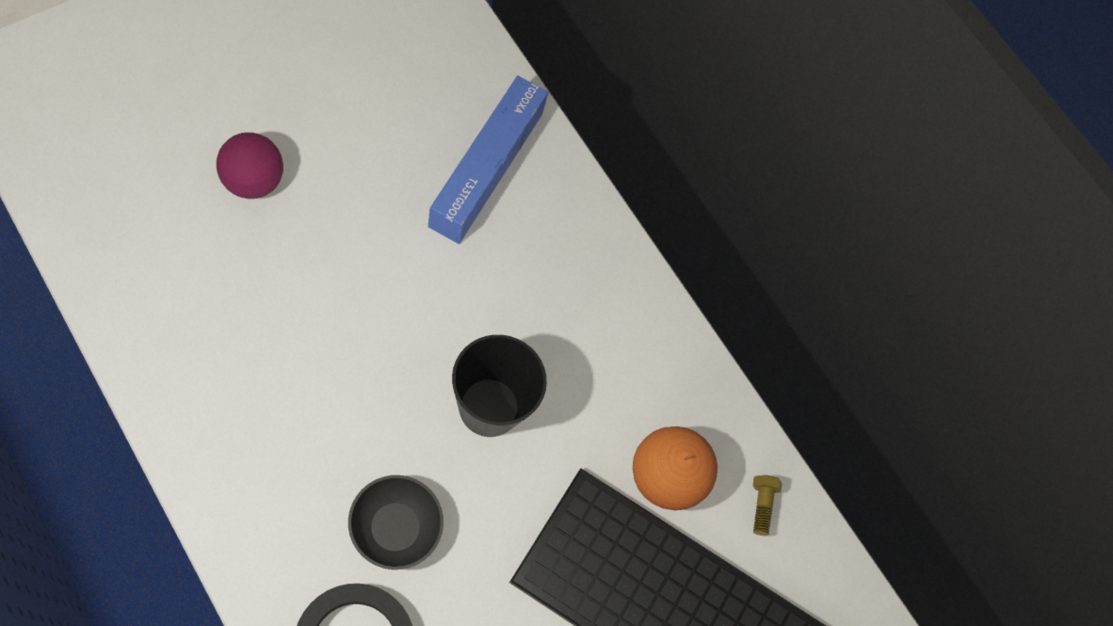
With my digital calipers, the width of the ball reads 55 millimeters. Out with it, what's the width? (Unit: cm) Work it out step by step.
Actual size = 5.5 cm (your figure)
So the width is 5.5 cm.
